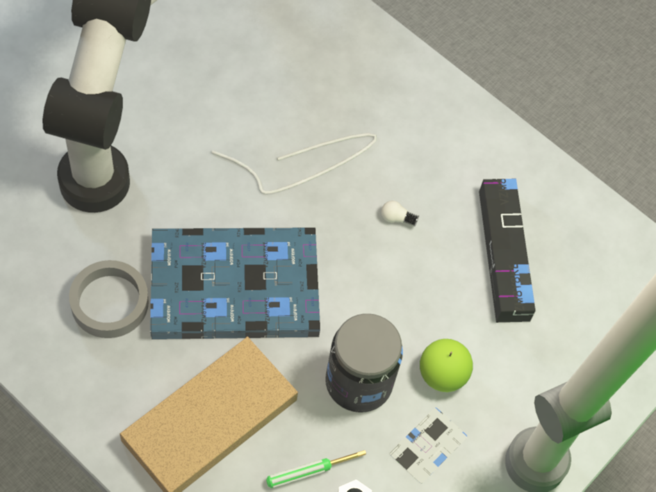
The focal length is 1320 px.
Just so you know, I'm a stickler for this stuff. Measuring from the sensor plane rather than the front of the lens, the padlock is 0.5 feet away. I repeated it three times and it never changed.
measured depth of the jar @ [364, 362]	5 feet
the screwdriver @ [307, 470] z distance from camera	5.1 feet
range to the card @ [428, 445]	5.3 feet
